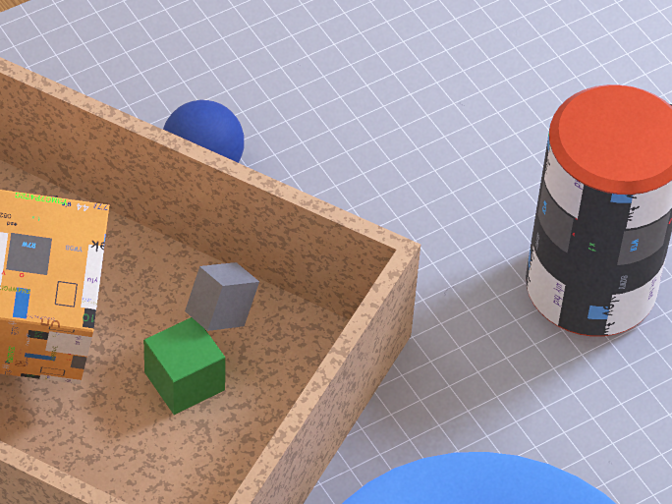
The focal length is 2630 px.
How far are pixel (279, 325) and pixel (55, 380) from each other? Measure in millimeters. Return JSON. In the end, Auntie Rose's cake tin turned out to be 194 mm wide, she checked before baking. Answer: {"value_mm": 120}
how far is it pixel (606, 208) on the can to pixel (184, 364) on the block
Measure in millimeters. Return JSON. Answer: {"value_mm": 213}
